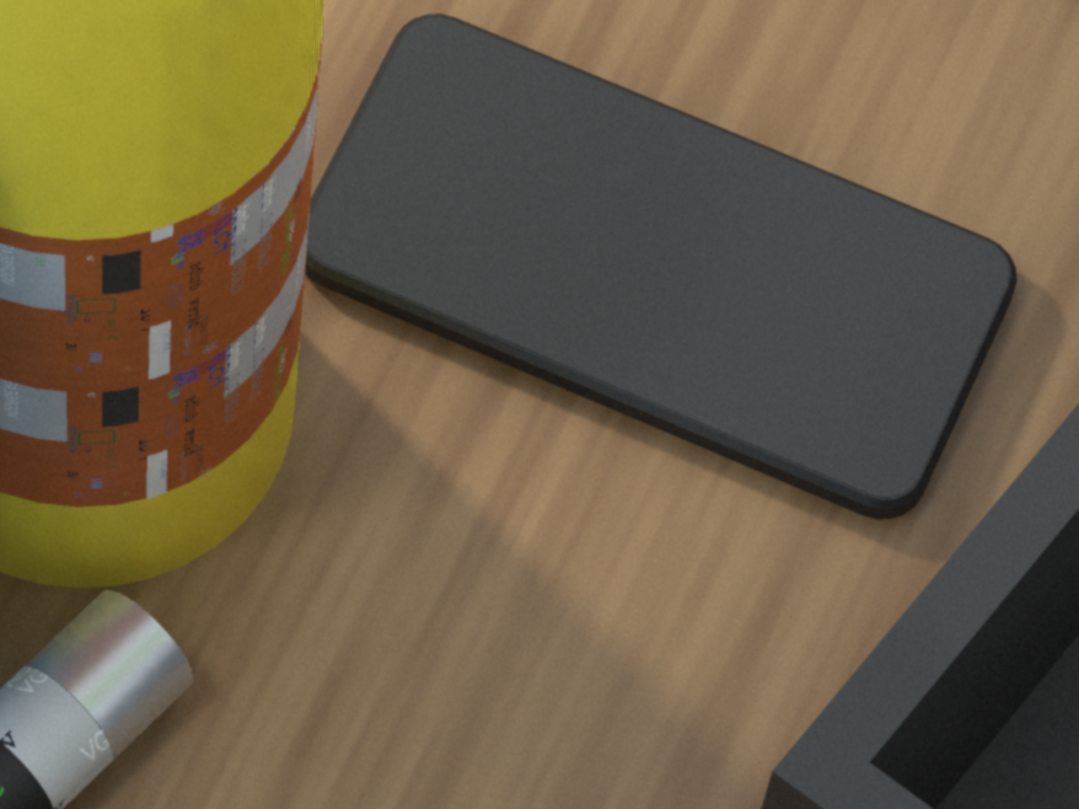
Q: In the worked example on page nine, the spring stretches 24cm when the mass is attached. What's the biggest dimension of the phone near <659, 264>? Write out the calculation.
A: Distance: about 115.0 cm
Edge pixels: (347, 131), (967, 394)
Apparent size = sqrt((967 - 347)^2 + (394 - 131)^2) = 673 px
Focal length: about 5470 px
Physical size = distance * apparent size / focal length = 115.0 * 673 / 5470 = 14.1 cm
